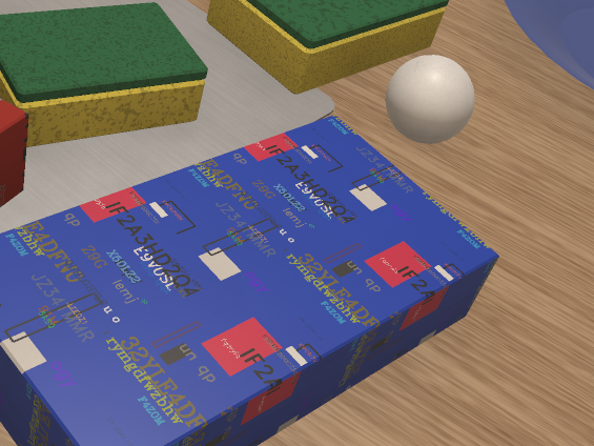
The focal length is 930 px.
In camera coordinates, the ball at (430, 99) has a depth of 43.3 cm.
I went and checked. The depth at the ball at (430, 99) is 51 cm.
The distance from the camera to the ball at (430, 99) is 51 cm.
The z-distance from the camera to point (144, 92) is 46.7 cm.
